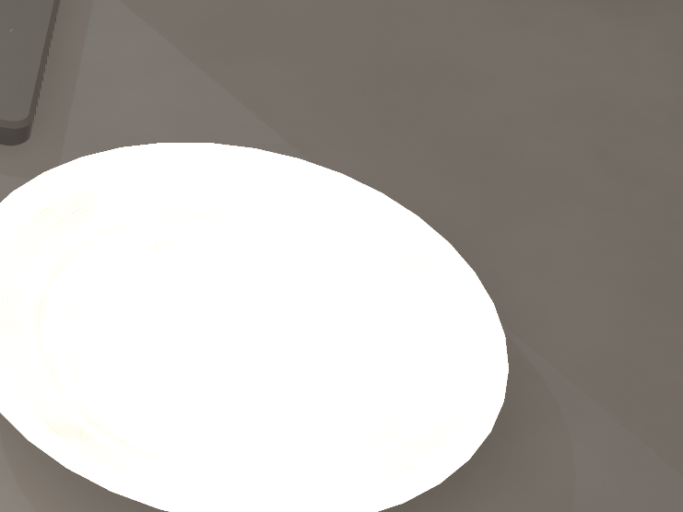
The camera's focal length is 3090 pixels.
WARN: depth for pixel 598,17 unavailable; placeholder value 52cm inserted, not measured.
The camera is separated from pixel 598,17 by 130cm.
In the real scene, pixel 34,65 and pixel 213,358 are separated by 16cm, point to point.
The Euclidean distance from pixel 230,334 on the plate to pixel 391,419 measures 7cm.
